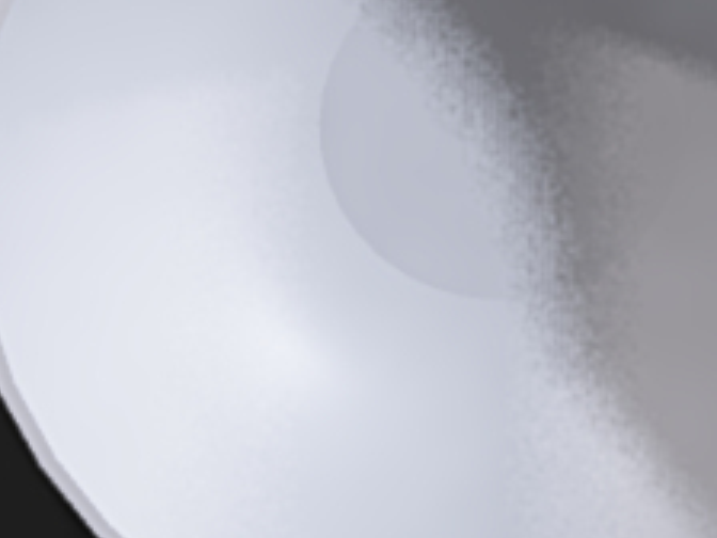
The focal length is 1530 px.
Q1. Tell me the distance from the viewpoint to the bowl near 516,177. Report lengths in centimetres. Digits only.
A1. 29.4

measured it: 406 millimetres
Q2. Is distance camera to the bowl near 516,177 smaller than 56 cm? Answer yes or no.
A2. yes

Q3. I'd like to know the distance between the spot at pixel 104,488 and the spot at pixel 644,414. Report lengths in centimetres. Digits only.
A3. 14.5

